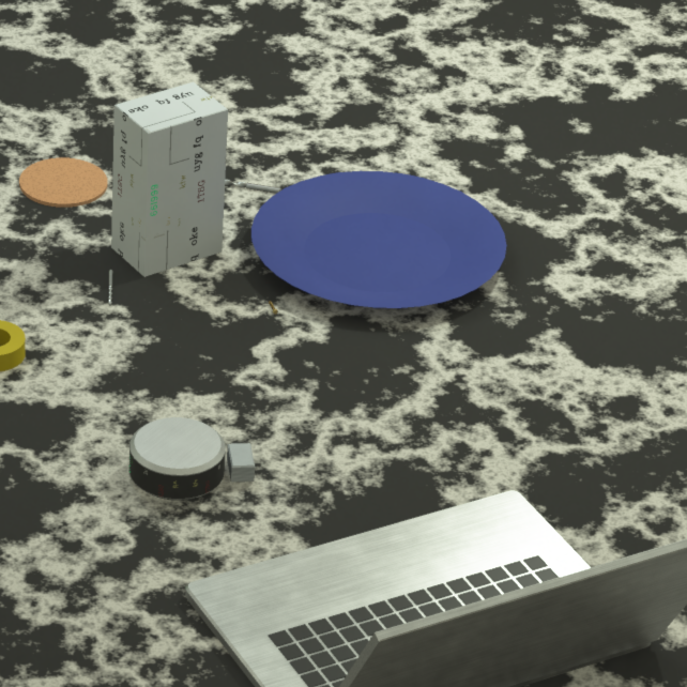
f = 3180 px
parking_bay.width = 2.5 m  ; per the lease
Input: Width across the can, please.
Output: 0.08 m.
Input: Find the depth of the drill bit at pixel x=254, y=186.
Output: 3.23 m.
